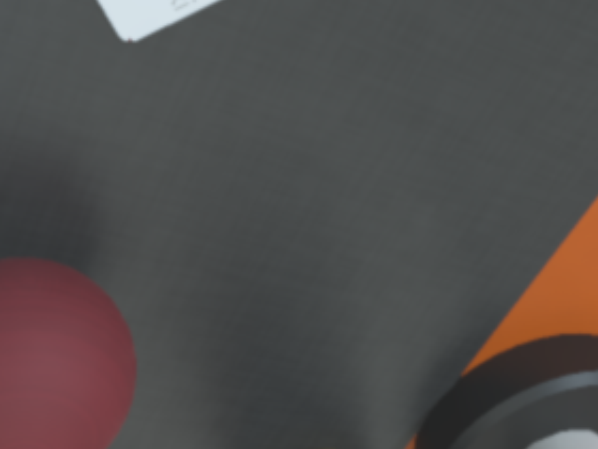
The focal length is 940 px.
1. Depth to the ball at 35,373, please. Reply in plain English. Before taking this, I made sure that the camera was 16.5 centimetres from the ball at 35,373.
16.5 centimetres, going by the figure you gave.
